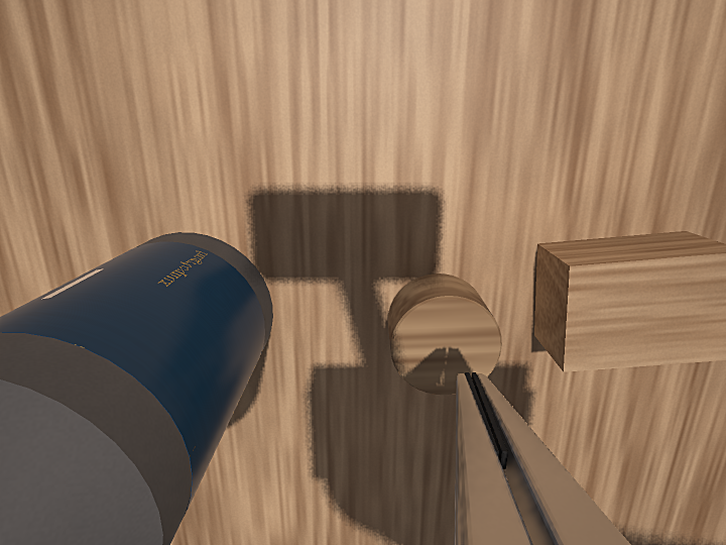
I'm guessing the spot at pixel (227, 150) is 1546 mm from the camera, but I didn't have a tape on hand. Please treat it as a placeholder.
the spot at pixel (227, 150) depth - 160 mm
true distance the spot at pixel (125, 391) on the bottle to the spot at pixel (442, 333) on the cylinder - 101 mm
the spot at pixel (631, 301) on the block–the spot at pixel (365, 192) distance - 99 mm
